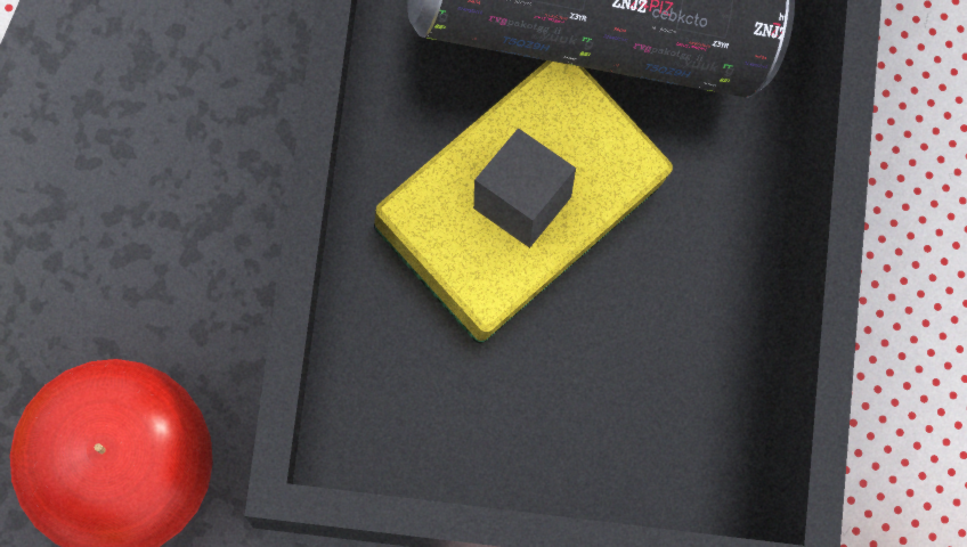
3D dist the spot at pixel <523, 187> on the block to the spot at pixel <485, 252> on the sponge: 3.6 centimeters
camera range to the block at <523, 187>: 65.8 centimeters
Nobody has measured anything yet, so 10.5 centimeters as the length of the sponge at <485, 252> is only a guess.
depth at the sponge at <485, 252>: 68.3 centimeters
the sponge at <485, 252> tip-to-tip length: 9.8 centimeters
